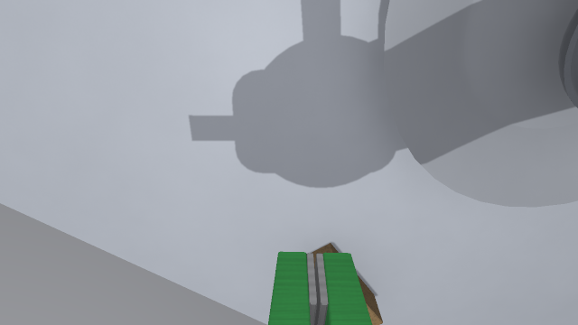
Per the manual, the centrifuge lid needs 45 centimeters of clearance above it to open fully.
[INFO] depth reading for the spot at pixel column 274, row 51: 16 centimeters
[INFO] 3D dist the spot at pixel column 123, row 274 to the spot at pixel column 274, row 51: 42 centimeters
